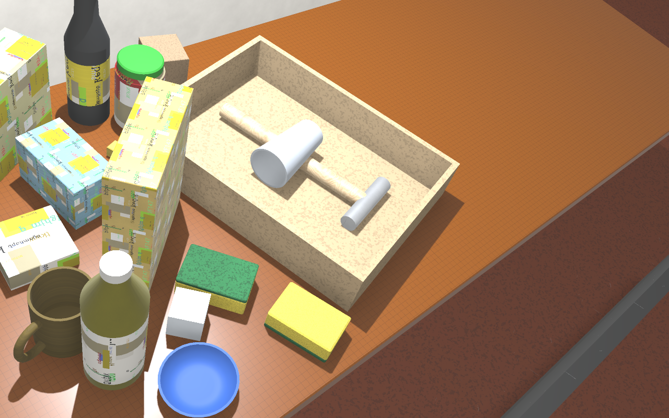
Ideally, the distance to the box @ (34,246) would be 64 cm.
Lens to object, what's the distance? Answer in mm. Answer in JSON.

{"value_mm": 829}

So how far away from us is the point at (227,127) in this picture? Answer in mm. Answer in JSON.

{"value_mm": 1081}

